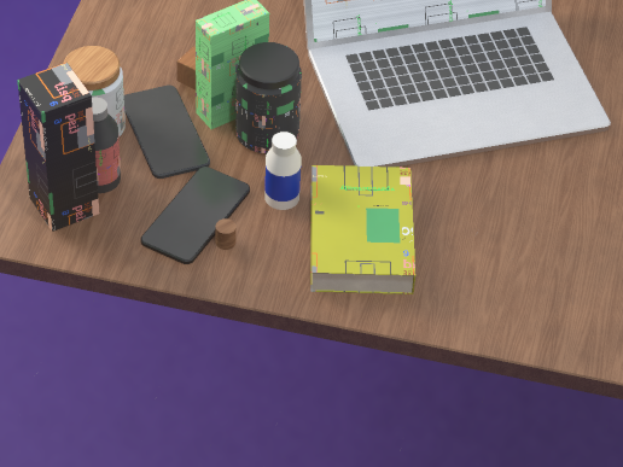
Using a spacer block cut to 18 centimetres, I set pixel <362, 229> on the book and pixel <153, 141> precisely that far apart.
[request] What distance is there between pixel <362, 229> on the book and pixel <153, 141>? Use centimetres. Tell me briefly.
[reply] 18 centimetres
